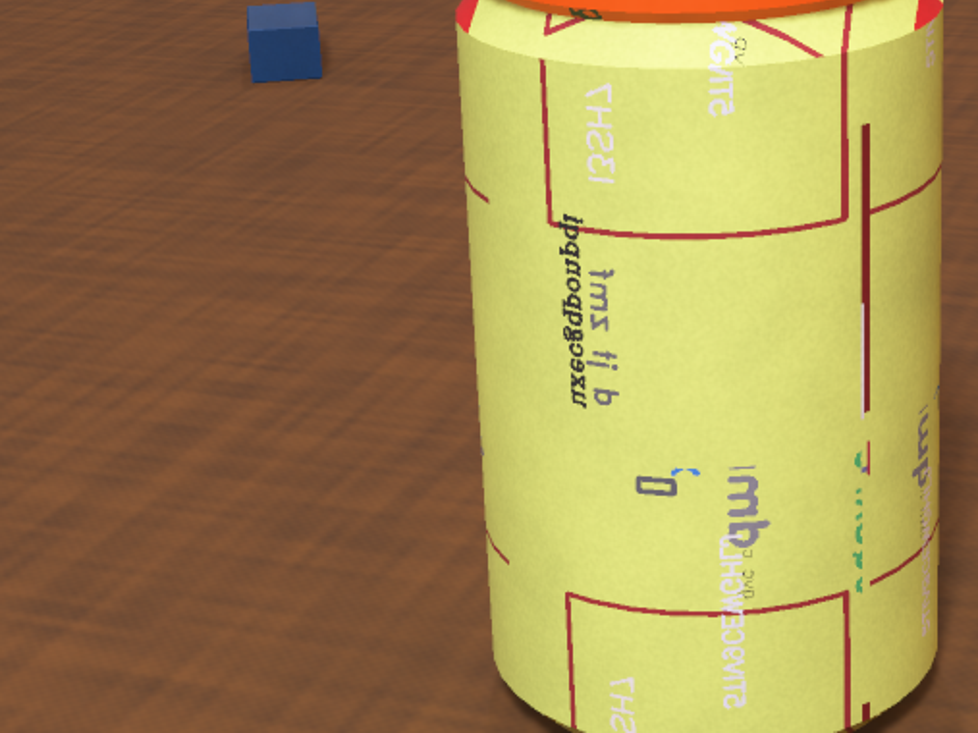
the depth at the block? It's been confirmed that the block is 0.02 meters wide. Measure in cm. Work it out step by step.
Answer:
Real span ≈ 2.0 cm (given)
Opposite edges: (250, 45), (319, 39)
Span in the image = √((319 - 250)² + (45 - 39)²) = 69 px
Focal length ≈ 2500 px
Depth = focal length × real span / span in the image = 2500 × 2.0 / 69 = 72.5 cm
